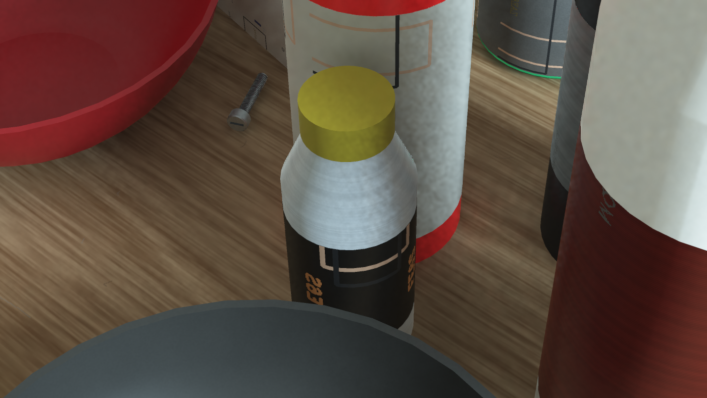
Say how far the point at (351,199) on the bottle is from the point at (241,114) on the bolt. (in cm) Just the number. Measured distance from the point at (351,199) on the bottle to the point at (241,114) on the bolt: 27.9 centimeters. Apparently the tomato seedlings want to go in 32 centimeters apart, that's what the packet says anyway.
27.9
